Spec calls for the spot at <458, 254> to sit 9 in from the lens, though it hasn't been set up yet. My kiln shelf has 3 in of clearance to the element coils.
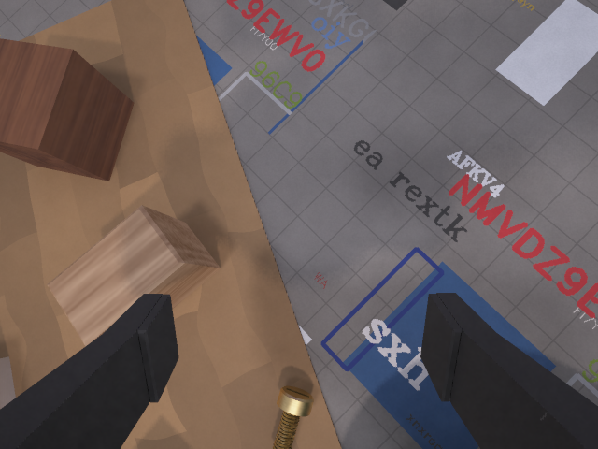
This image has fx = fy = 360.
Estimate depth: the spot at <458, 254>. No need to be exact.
The z-distance from the camera to the spot at <458, 254> is 7 in.
